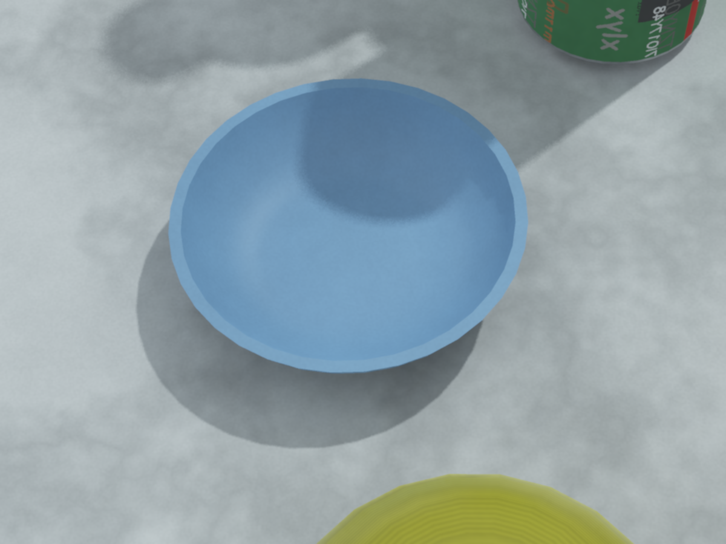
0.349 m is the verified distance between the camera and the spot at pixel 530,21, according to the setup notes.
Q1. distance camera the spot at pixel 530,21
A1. 0.349 m

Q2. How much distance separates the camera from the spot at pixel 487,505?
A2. About 0.219 m

